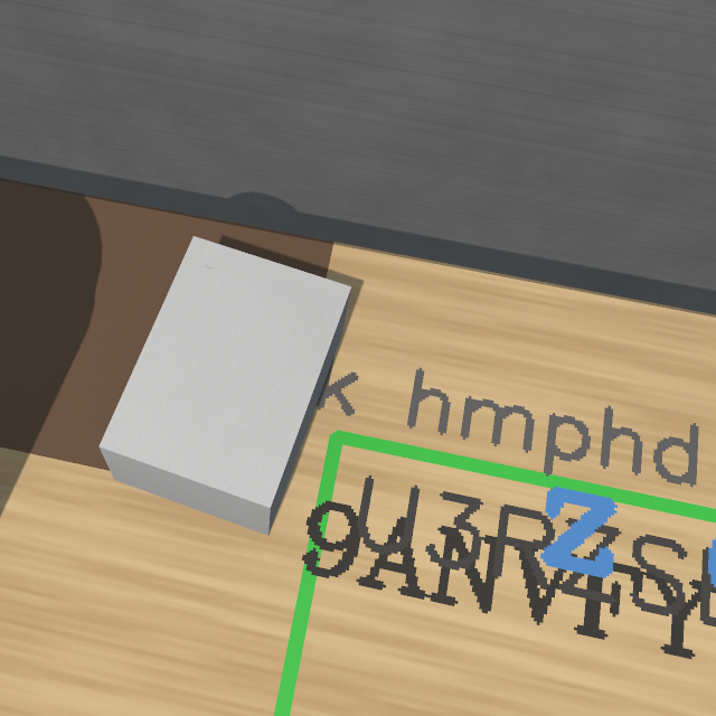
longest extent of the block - 6.1 cm
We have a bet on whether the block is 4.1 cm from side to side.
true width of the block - 4.2 cm
